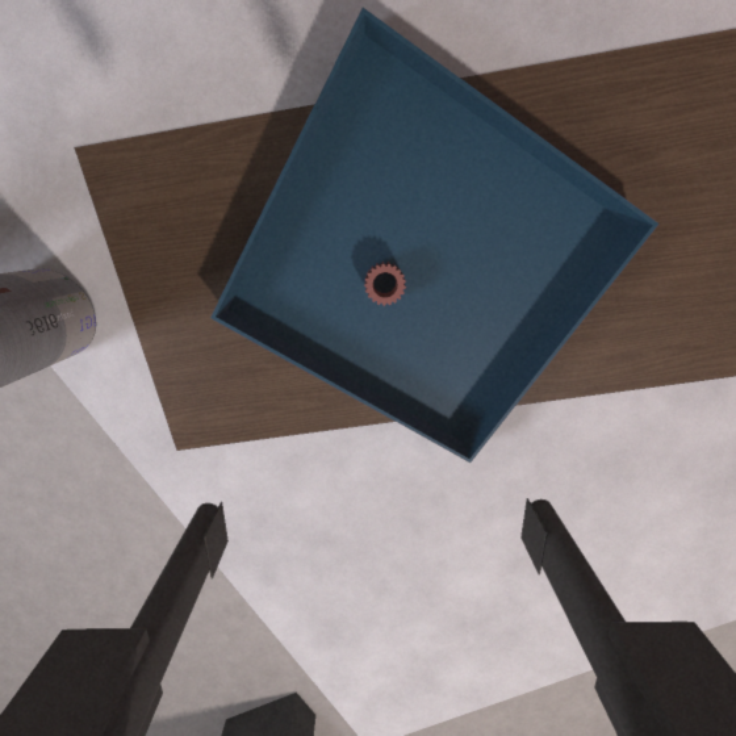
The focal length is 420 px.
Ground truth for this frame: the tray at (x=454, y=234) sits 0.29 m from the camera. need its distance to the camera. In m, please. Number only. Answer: 0.29
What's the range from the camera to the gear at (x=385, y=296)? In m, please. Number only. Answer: 0.29
